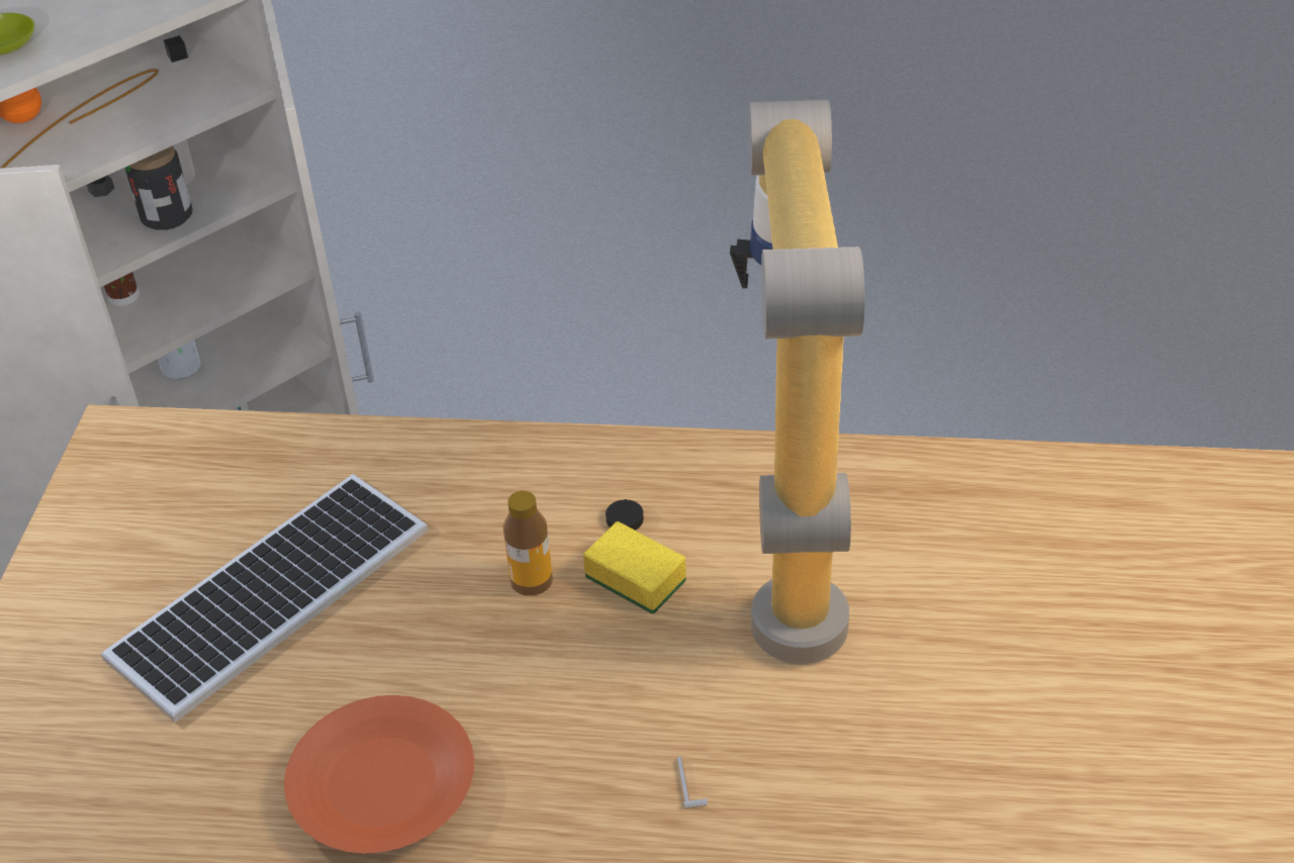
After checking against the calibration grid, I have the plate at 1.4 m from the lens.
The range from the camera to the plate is 1.4 m.
